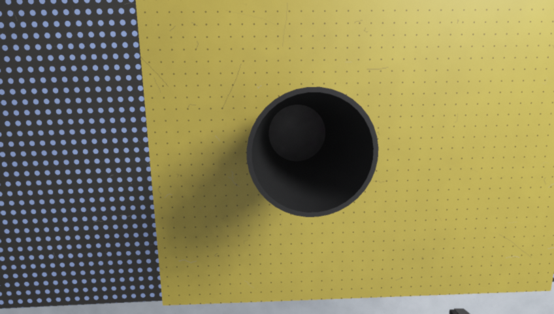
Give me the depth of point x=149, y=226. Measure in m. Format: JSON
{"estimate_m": 0.315}
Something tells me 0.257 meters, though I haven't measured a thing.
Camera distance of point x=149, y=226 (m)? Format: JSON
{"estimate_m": 0.315}
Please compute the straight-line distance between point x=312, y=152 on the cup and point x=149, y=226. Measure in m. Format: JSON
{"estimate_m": 0.162}
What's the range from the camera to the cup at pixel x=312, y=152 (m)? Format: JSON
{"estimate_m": 0.303}
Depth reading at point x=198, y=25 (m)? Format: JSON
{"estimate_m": 0.283}
